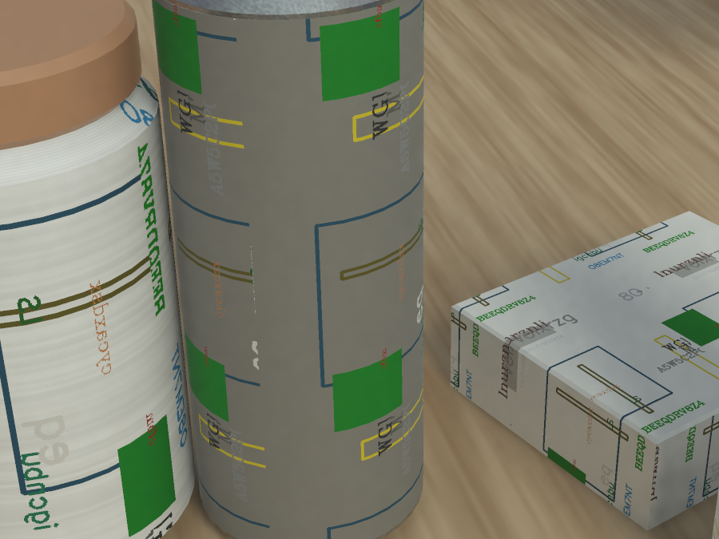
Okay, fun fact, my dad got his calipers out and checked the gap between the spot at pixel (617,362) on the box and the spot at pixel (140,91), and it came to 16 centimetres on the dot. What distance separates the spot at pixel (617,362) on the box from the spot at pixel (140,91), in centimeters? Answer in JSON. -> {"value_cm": 16}
